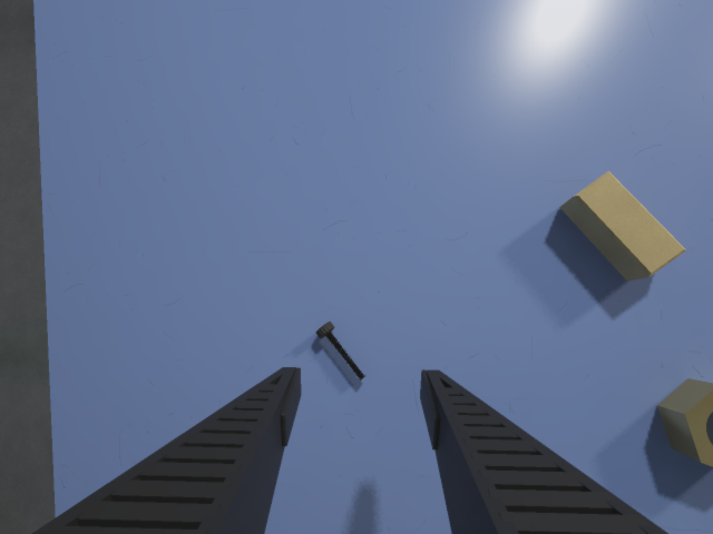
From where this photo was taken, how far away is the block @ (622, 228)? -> Approximately 0.16 m.
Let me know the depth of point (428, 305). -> Approximately 0.18 m.
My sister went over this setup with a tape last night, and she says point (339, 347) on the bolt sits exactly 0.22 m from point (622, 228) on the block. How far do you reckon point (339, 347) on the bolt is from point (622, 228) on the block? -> 0.22 m.
